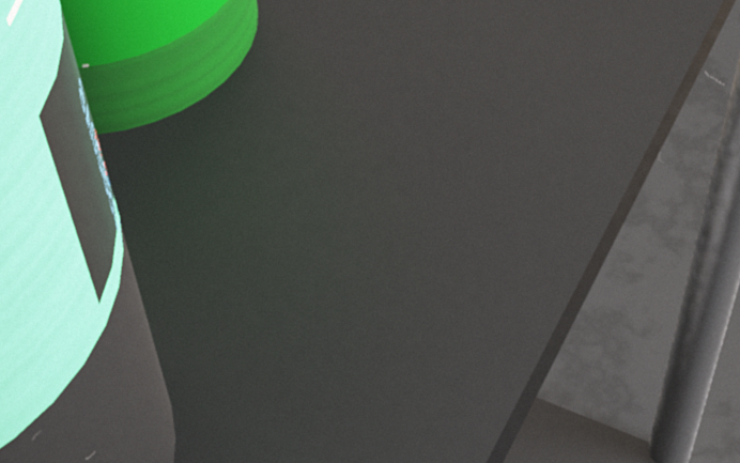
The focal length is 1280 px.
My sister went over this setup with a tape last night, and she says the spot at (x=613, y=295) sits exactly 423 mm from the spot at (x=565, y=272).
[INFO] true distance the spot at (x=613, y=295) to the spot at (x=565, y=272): 423 mm
